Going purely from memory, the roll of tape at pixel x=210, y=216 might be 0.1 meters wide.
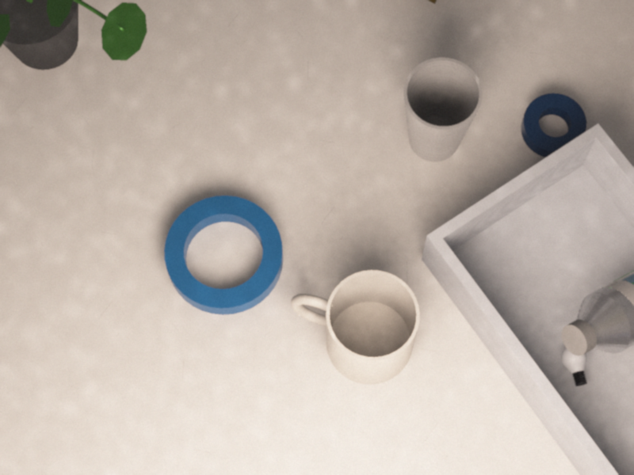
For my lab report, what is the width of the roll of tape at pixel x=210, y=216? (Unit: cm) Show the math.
Distance from the camera ≈ 134.5 cm
Edges: (166, 269), (282, 240)
Apparent span = √((282 - 166)² + (269 - 240)²) = 120 px
Focal length ≈ 1400 px
Actual span = distance from the camera × apparent span / focal length = 134.5 × 120 / 1400 = 11.5 cm
